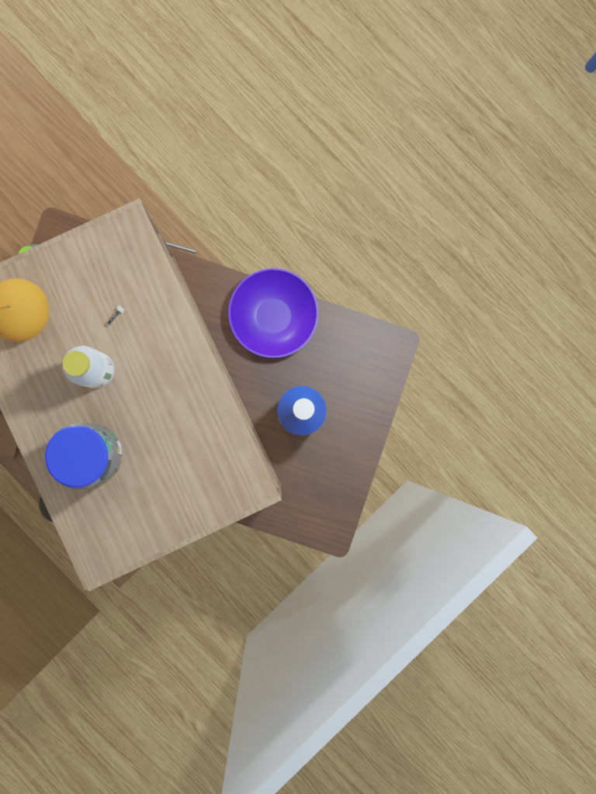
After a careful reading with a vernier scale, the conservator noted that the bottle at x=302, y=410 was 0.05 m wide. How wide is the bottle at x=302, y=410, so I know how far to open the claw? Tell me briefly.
Edge to edge, the bottle at x=302, y=410 spans 0.05 m.
